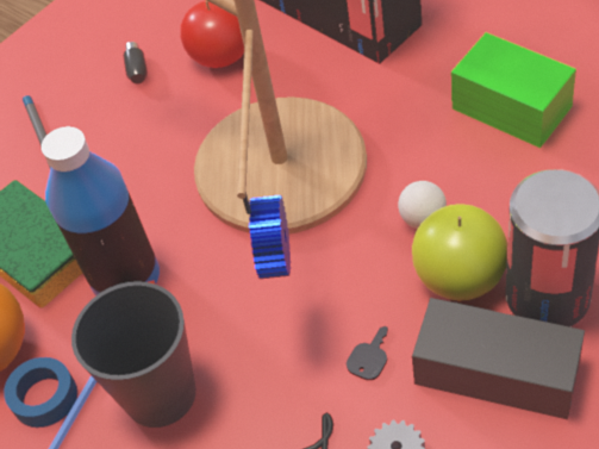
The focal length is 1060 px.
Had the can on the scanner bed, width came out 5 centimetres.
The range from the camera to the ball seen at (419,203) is 67 centimetres.
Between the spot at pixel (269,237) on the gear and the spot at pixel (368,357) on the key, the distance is 12 centimetres.
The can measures 5 centimetres across.
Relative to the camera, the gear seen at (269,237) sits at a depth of 55 centimetres.
